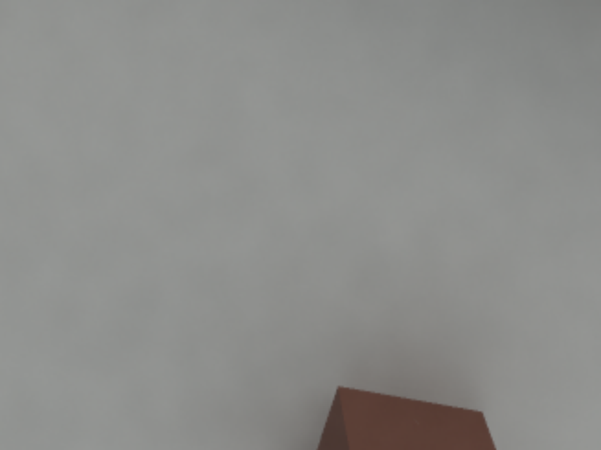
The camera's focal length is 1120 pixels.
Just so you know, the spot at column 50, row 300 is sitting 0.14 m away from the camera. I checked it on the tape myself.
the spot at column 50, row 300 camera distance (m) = 0.14
